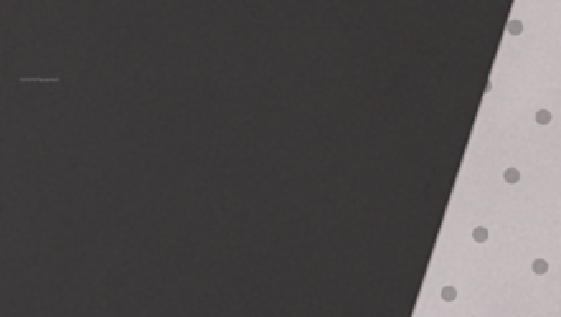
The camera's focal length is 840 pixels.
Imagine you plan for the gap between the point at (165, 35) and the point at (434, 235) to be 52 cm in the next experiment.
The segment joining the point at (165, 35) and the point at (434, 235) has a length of 7.8 cm.
